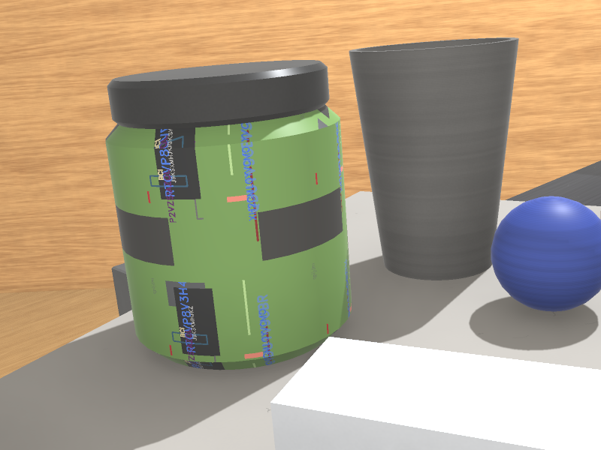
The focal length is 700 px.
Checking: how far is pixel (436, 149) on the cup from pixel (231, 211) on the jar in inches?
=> 4 inches
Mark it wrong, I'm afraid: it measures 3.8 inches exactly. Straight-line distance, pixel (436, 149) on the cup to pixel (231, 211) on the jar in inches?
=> 3.8 inches
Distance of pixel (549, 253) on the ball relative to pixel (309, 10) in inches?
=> 83 inches
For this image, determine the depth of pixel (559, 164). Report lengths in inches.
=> 90.3 inches
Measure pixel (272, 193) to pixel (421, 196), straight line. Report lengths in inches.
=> 3.4 inches
